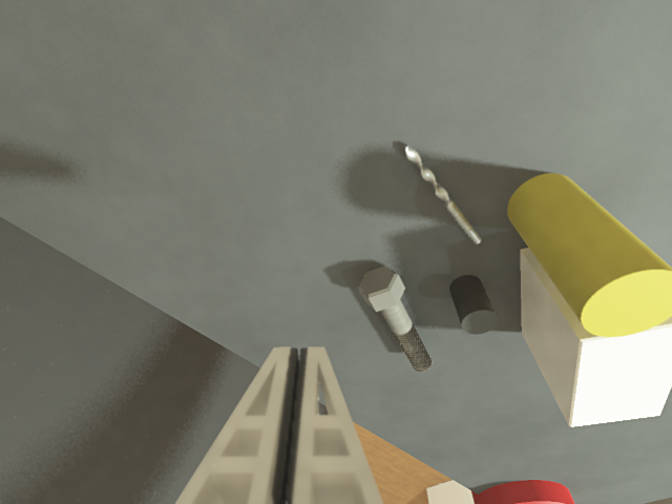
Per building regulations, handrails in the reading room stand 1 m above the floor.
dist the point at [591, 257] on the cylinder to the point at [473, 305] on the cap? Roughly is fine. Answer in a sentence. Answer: They're about 0.06 m apart.
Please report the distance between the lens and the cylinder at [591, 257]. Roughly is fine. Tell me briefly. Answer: 0.11 m or so.
